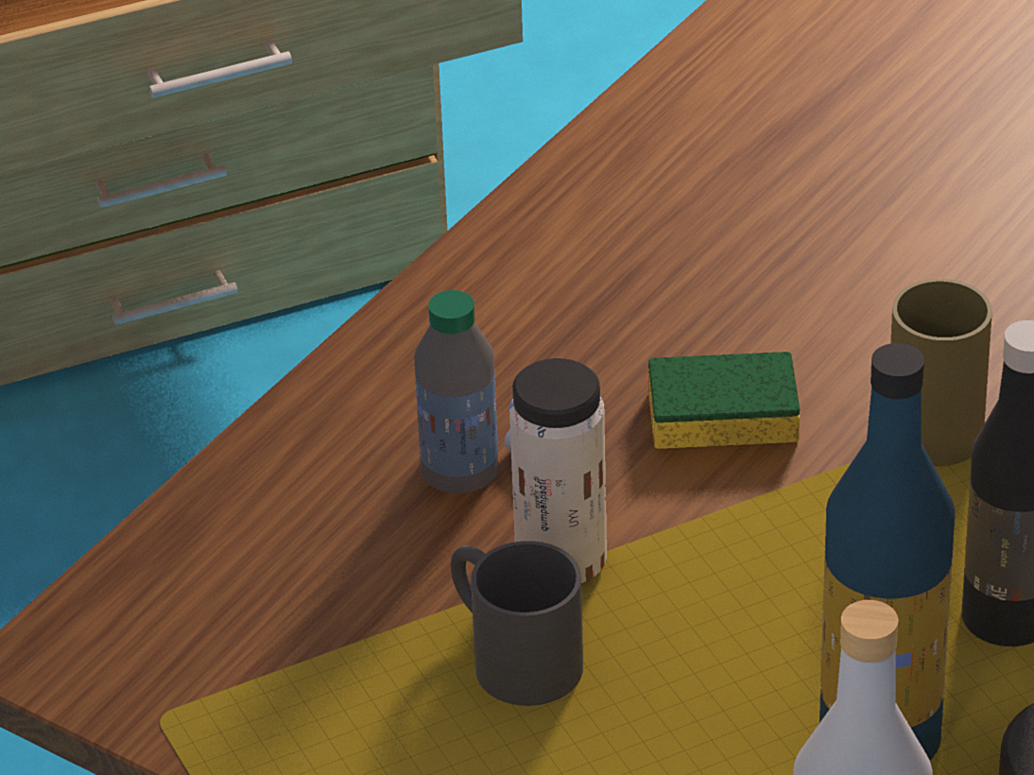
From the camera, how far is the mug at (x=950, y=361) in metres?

2.4 m.

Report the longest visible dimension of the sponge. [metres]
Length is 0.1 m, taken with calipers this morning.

0.1 m.

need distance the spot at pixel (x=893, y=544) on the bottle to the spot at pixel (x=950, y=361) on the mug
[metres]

0.3 m.

